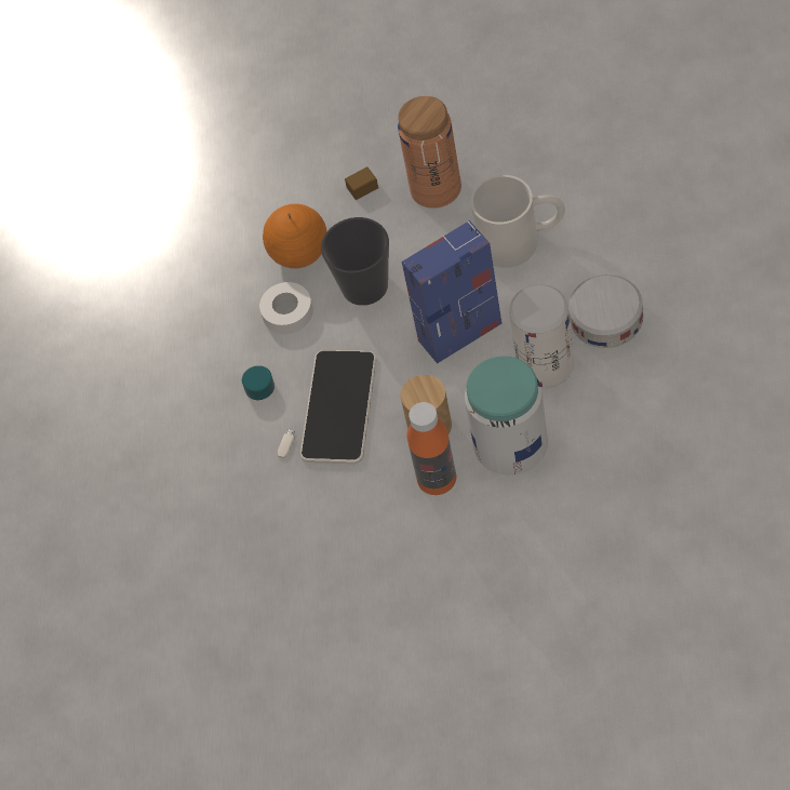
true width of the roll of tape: 0.06 m
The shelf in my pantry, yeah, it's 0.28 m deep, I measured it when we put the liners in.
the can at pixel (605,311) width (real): 0.08 m
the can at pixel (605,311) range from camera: 2.48 m
